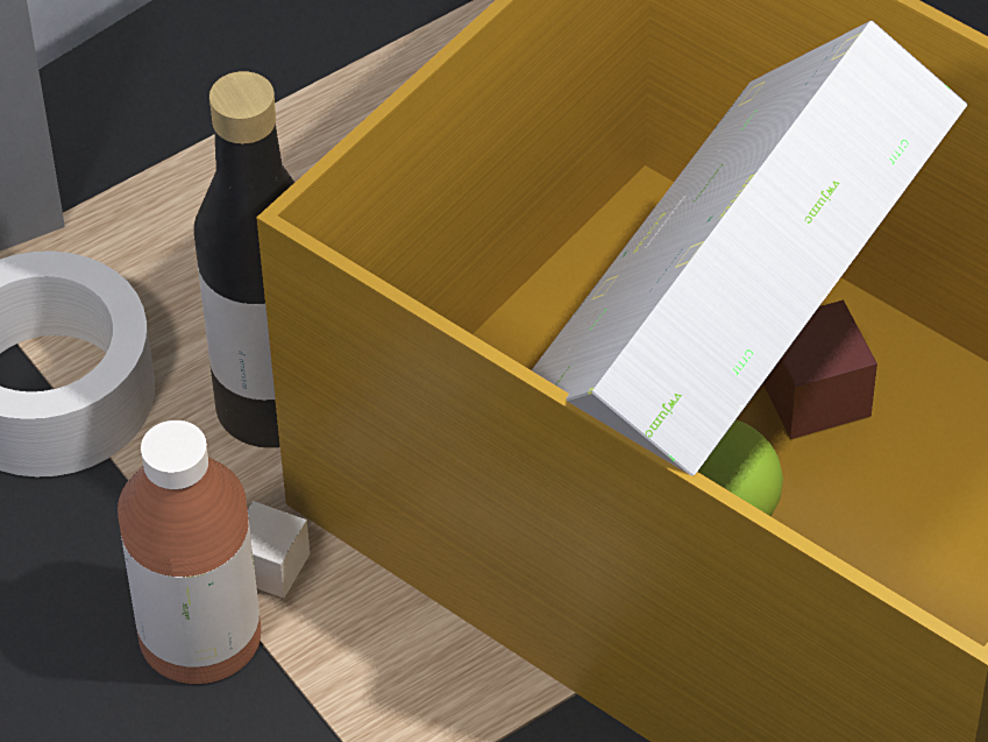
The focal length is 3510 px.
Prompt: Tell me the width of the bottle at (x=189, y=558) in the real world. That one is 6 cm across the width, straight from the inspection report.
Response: According to the information above, 6 cm.

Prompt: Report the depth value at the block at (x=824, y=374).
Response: 180 cm from the camera.

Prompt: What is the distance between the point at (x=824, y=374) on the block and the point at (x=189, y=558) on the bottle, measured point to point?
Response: I get 35 cm.

